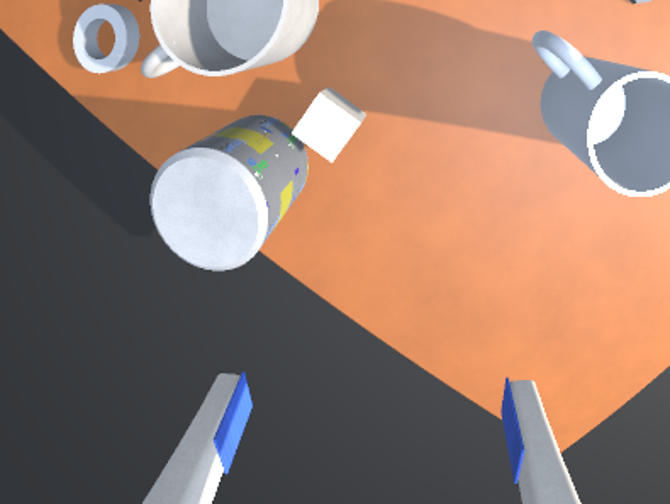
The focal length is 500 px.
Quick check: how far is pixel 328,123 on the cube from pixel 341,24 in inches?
~2.9 inches
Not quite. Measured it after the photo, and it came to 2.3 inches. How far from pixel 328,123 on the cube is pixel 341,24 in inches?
2.3 inches
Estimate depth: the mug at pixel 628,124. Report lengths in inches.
~9.4 inches
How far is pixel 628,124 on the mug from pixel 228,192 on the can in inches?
~8.5 inches
